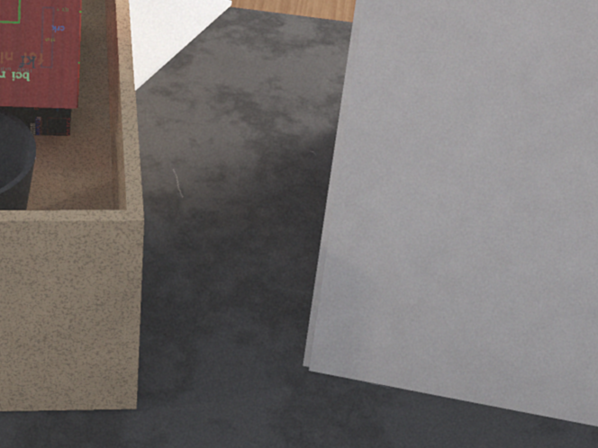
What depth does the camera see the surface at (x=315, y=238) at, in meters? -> about 0.805m
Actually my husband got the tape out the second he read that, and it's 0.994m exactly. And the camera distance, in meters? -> 0.994m
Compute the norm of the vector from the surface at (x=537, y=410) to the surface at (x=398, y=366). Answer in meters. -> about 0.089m
